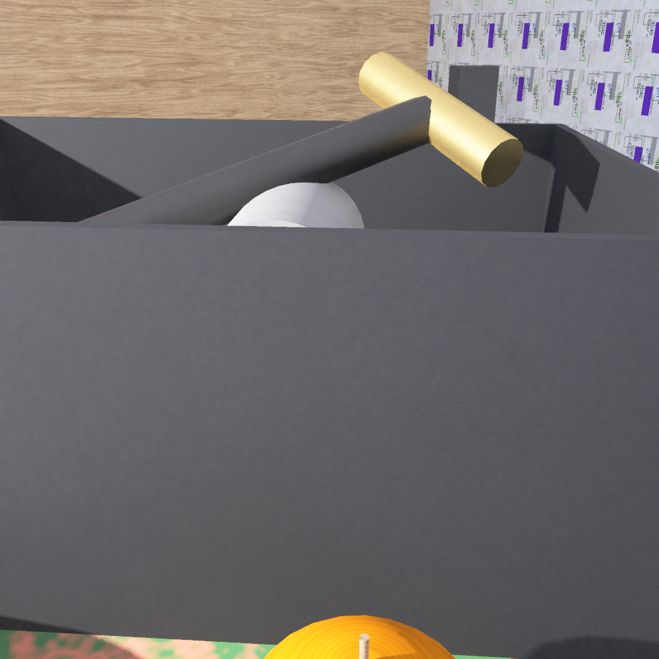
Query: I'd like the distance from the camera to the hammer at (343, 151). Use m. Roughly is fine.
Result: roughly 0.36 metres
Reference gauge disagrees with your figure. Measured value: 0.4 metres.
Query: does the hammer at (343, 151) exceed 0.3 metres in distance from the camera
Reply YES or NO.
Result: YES
